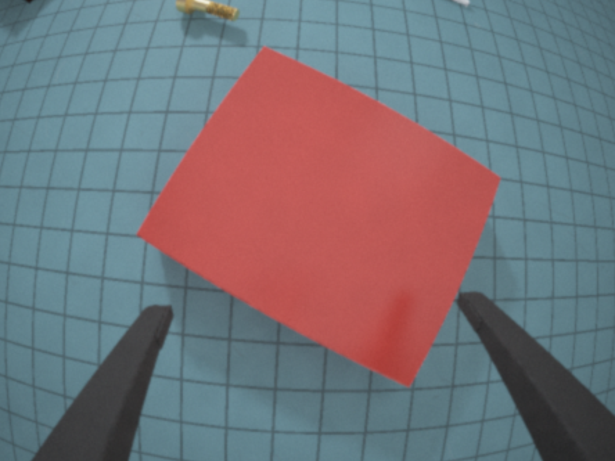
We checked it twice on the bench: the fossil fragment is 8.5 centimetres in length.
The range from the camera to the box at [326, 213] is 13.4 centimetres.
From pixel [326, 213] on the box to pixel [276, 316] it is 4.3 centimetres.
